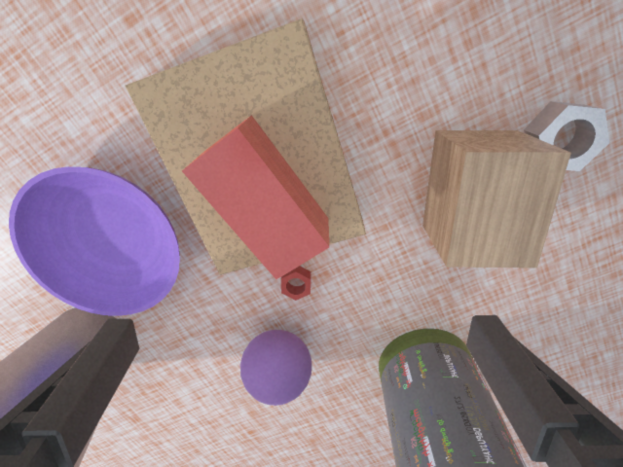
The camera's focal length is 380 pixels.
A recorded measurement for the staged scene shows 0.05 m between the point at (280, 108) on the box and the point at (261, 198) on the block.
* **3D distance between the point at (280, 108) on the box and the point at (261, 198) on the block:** 0.05 m
